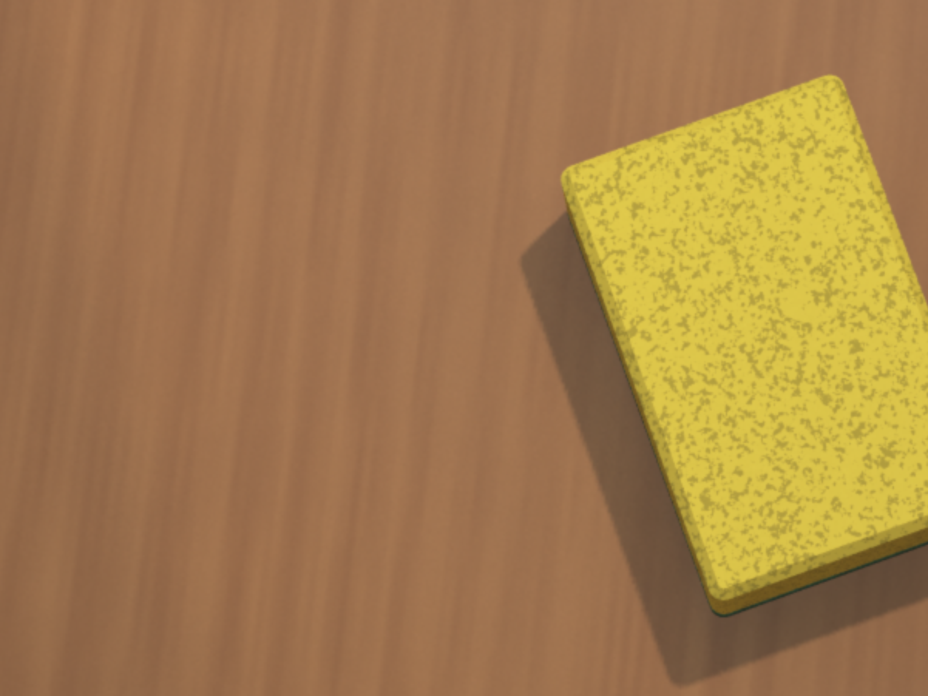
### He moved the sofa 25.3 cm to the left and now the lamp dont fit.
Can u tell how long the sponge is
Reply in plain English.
The overall length of the sponge works out to 9.2 cm.

